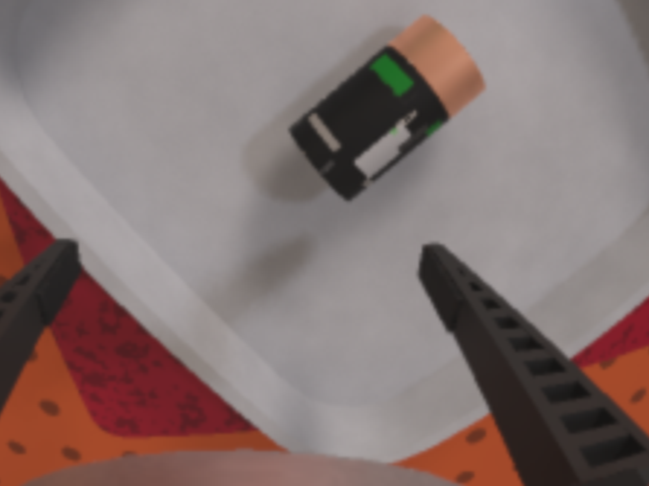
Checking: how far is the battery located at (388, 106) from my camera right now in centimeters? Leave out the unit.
14.7

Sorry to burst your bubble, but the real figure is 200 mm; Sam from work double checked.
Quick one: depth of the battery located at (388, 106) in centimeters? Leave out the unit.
20

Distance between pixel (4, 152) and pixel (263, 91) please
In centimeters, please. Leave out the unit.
12.9

